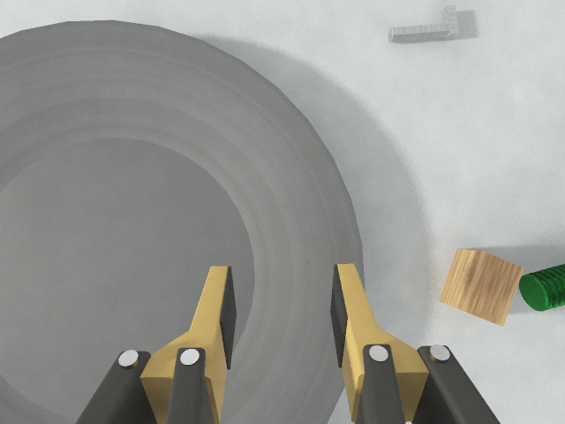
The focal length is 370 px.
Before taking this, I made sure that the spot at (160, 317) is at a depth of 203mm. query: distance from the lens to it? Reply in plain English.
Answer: It's 203mm away.
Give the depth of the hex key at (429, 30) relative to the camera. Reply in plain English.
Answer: That's 214mm.
